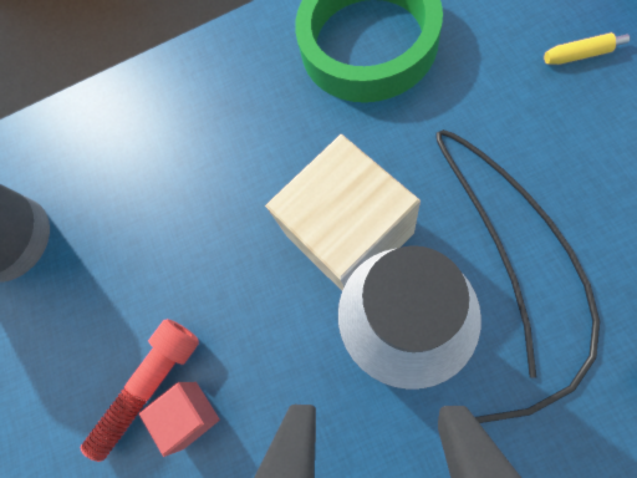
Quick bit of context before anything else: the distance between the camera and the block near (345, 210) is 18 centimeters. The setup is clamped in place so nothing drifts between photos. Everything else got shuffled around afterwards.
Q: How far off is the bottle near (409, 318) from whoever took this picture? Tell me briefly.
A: 10 centimeters.
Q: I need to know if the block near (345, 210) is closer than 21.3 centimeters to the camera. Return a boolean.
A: true
